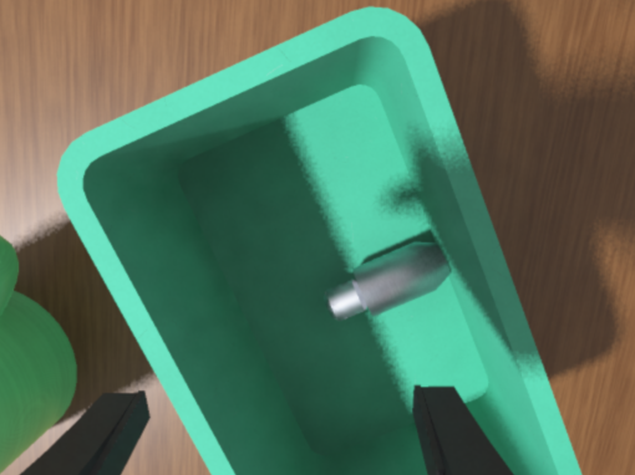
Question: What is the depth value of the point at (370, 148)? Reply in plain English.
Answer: The range from the camera to the point at (370, 148) is 17 cm.

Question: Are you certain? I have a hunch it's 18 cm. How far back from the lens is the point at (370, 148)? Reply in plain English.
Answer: The depth of the point at (370, 148) is 17 cm.

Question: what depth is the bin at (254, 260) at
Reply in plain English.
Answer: The distance between the lens and the bin at (254, 260) is 17.9 cm.

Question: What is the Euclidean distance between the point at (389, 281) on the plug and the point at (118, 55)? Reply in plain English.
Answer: The straight-line distance between the point at (389, 281) on the plug and the point at (118, 55) is 12.5 cm.

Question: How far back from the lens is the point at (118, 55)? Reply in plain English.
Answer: The point at (118, 55) is at a depth of 17.3 cm.

